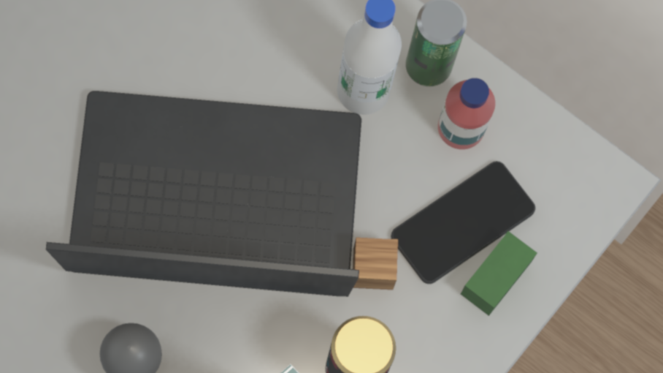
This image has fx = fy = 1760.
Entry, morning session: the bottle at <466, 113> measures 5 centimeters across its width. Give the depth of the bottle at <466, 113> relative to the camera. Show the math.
Actual span = 5.0 cm, as given
Endpoints: (444, 104), (489, 122)
Span in pixels = sqrt((489 - 444)**2 + (122 - 104)**2) = 48 px
Depth = focal length * actual span / span in pixels = 1760 * 5.0 / 48 = 183.3 cm
